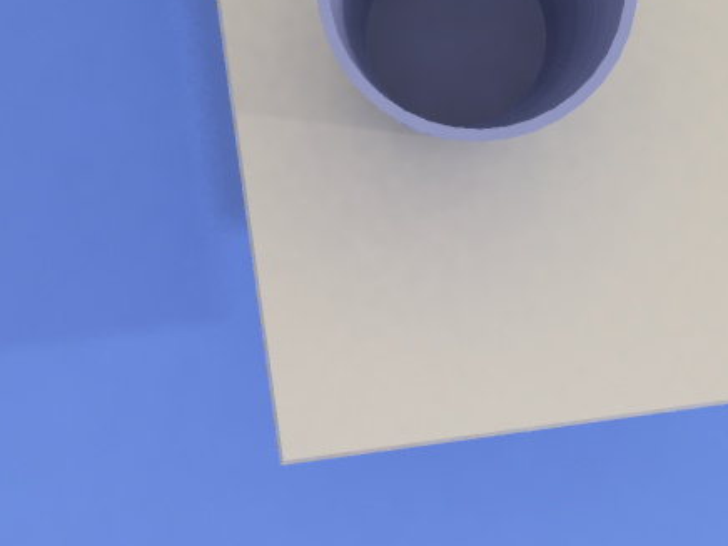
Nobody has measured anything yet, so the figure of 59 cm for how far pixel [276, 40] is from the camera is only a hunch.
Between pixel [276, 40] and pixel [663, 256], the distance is 12 cm.
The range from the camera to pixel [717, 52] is 78 cm.
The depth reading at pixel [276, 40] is 78 cm.
